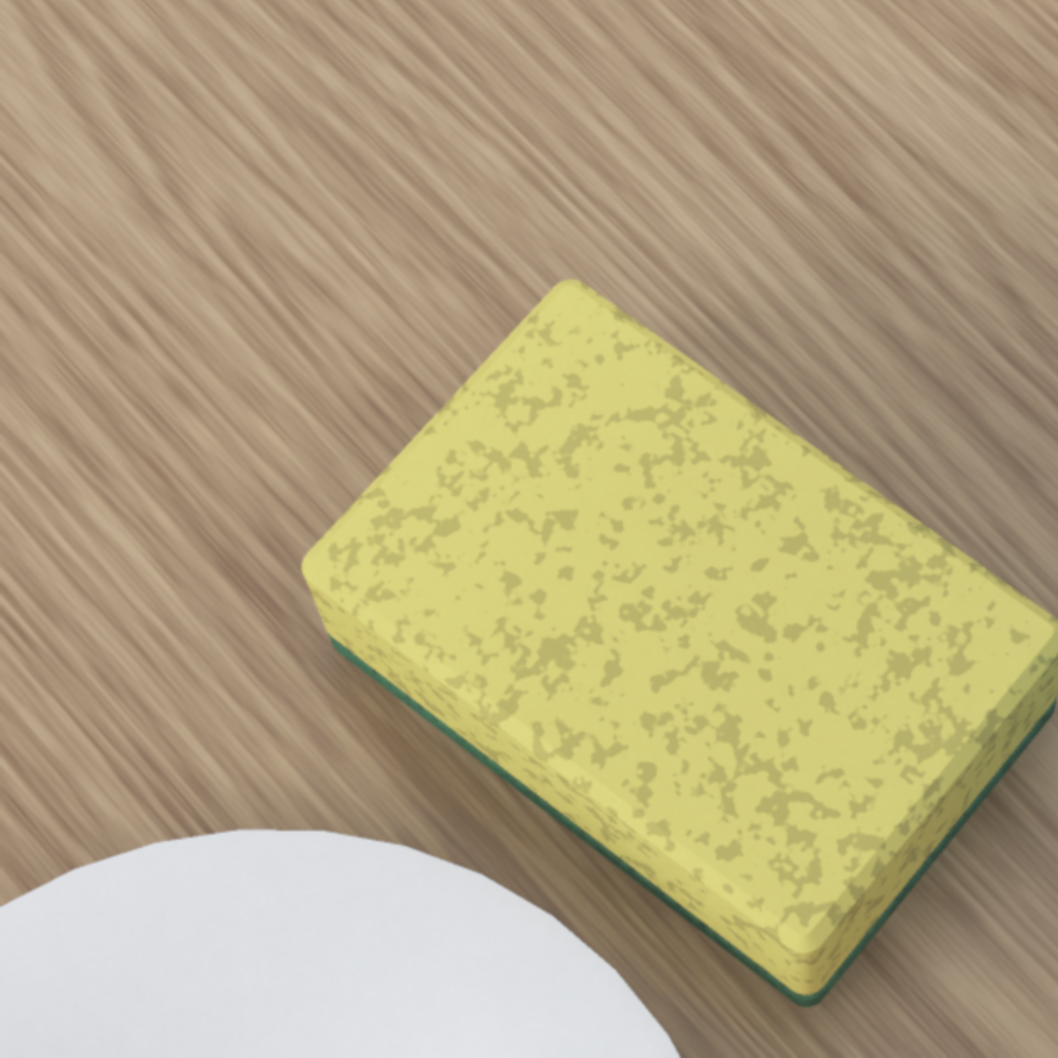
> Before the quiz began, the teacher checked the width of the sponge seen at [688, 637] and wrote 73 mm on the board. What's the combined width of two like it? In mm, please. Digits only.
146
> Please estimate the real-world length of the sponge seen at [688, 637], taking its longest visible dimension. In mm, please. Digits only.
108
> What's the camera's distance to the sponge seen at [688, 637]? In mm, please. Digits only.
500
